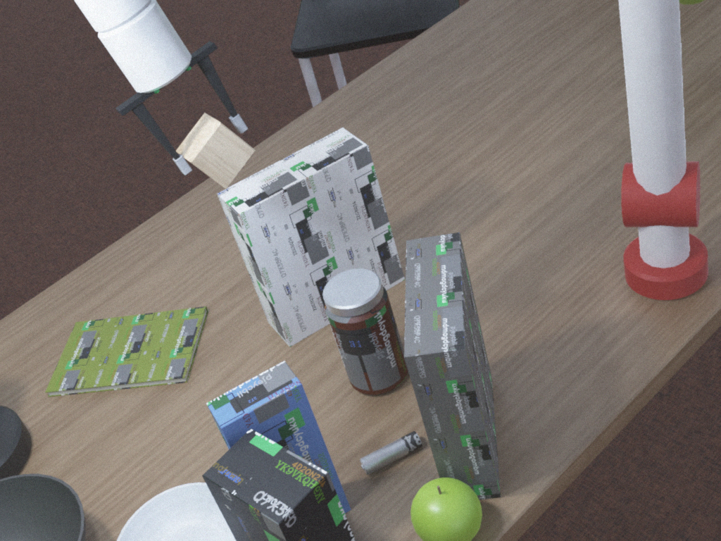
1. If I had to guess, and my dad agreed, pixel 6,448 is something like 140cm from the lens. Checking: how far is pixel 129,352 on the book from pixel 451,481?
Approx. 51.4cm.
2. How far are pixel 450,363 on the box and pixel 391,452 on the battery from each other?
Approx. 20.7cm.
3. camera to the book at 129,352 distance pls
Approx. 127.6cm.
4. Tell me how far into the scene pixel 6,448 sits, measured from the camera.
Approx. 115.4cm.
